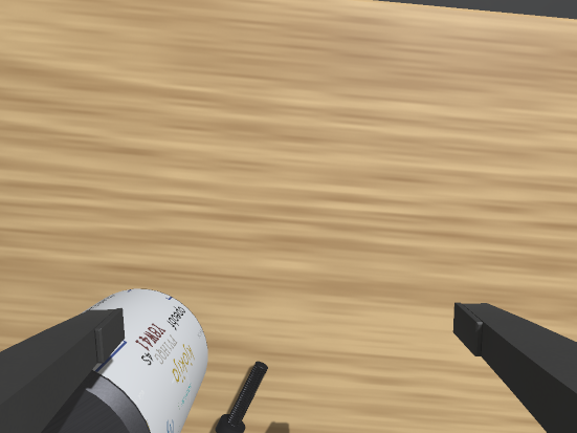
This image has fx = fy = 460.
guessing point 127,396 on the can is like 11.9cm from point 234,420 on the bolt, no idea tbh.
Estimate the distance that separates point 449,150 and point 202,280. About 15.4cm.
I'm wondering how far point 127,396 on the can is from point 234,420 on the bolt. About 11.4cm.
